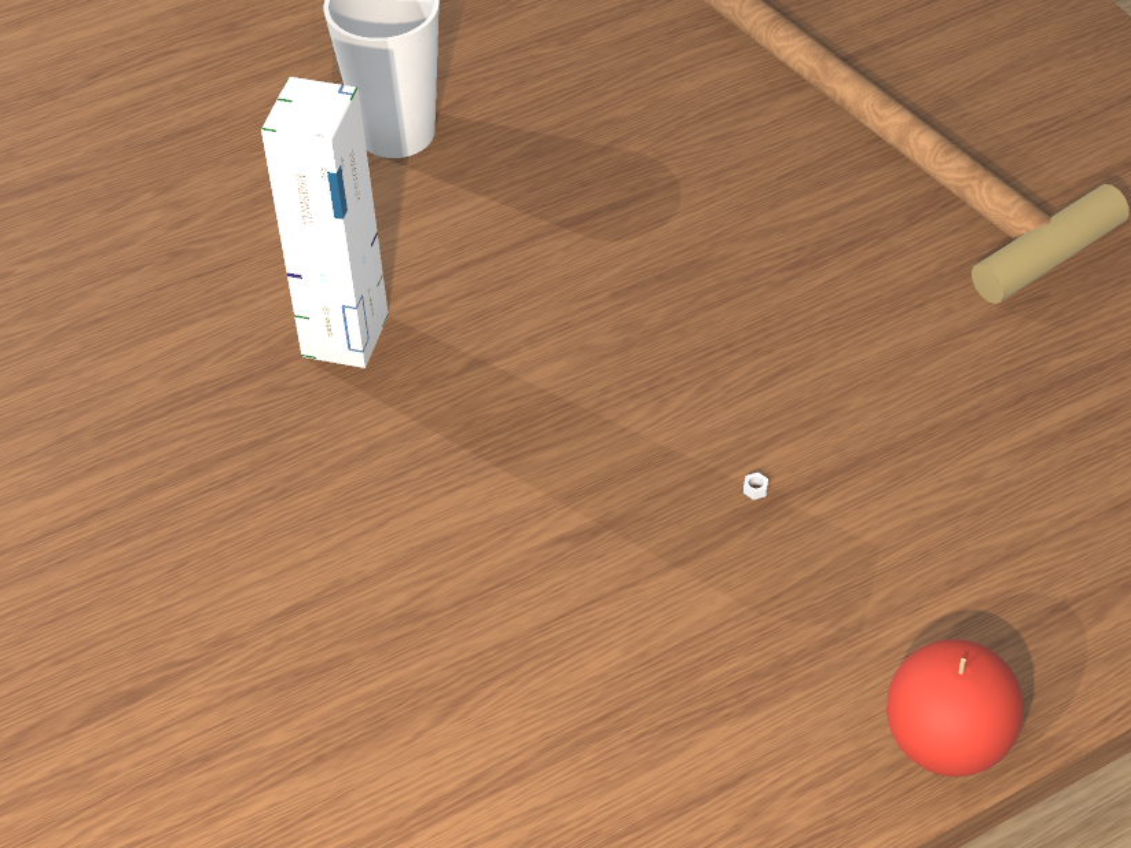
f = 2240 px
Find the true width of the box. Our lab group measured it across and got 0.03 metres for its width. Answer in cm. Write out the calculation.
True size ≈ 3.0 cm (as stated)
No estimate is needed, so the answer is 3.0 cm.
